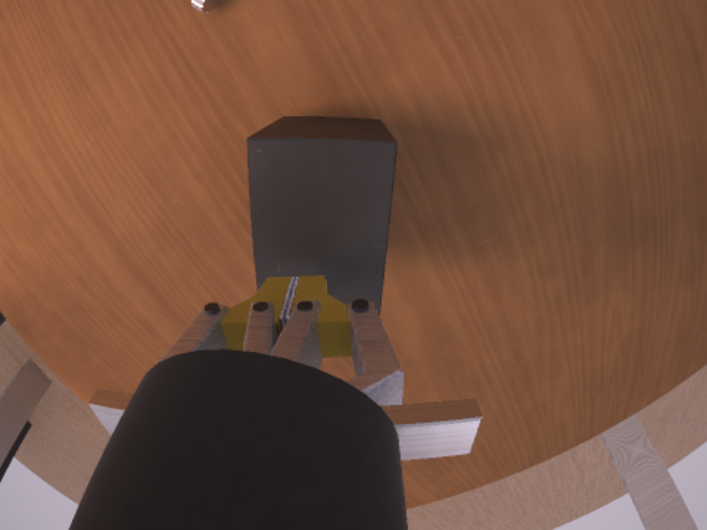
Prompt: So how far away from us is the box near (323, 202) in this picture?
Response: about 12.2 centimeters

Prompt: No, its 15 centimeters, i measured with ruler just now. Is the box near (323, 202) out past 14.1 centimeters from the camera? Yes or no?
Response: yes

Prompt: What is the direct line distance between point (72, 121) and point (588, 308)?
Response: about 48.8 centimeters

